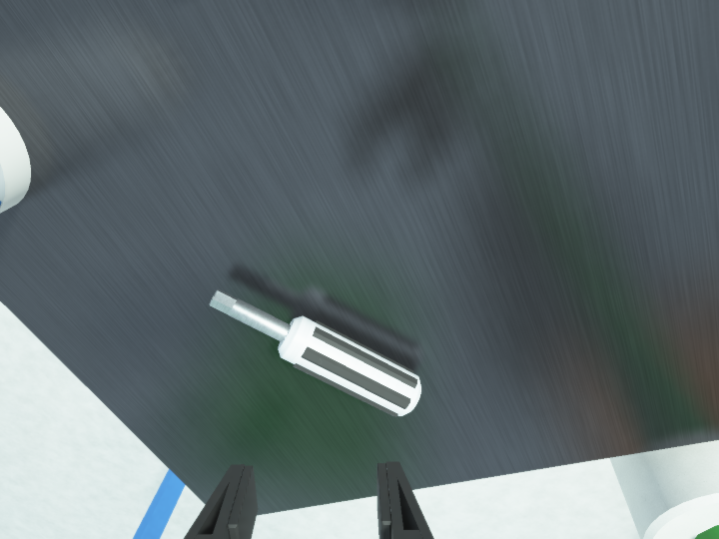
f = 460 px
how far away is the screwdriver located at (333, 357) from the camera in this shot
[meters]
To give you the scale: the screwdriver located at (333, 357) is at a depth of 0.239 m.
0.239 m
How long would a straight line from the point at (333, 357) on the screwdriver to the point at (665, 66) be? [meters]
0.188 m
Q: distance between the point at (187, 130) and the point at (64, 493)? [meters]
2.742 m
